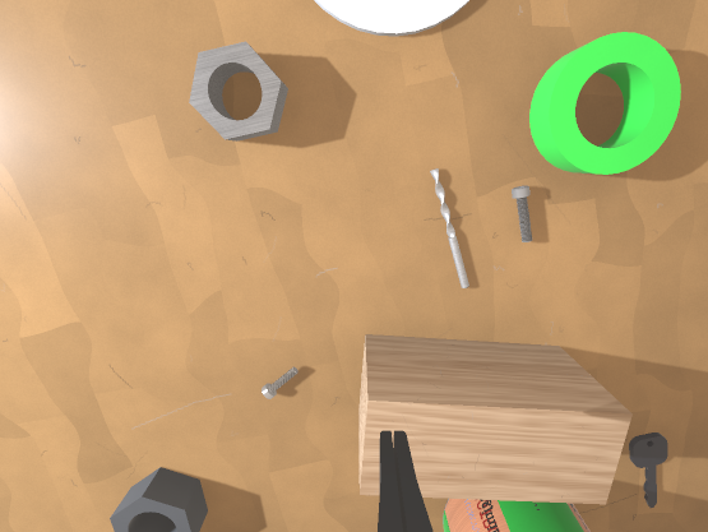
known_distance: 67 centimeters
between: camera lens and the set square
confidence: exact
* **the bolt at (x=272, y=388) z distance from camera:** 20.5 centimeters
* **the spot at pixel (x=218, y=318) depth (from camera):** 20.1 centimeters
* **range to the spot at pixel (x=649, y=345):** 20.2 centimeters
